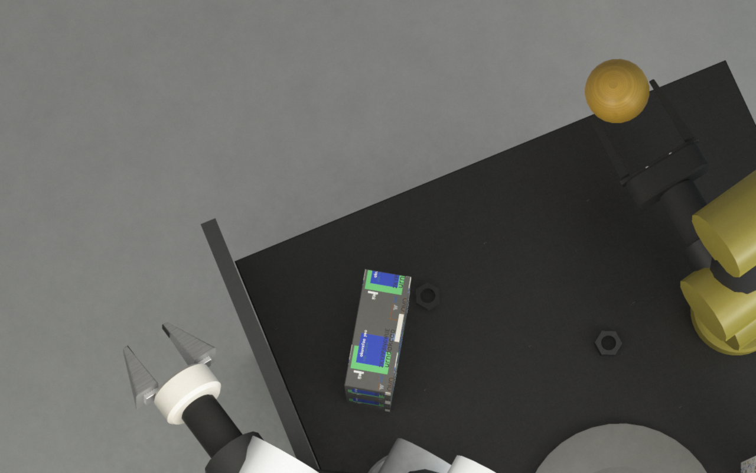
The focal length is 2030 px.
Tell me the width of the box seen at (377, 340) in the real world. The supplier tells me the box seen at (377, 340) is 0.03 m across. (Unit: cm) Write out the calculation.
True span ~ 3.0 cm, as given
Answer: 3.0 cm
